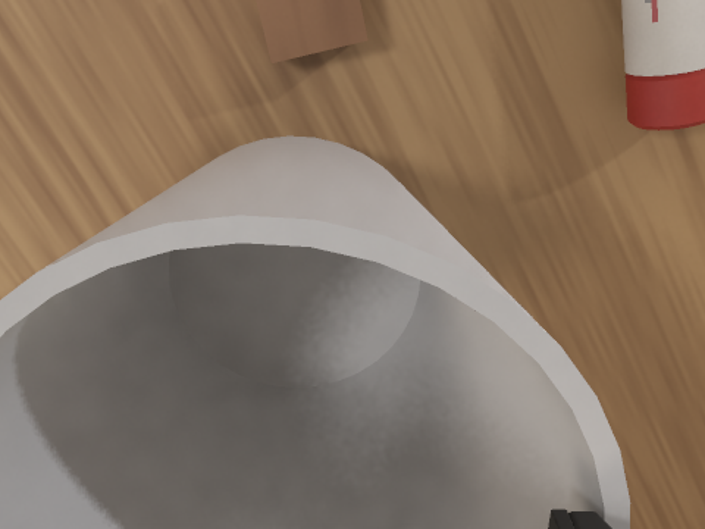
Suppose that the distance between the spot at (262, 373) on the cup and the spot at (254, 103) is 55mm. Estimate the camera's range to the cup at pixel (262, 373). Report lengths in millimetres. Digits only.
169
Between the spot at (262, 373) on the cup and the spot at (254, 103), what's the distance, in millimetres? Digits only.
55
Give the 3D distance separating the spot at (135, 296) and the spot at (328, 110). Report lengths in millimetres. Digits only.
49
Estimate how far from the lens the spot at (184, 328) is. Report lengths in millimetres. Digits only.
164
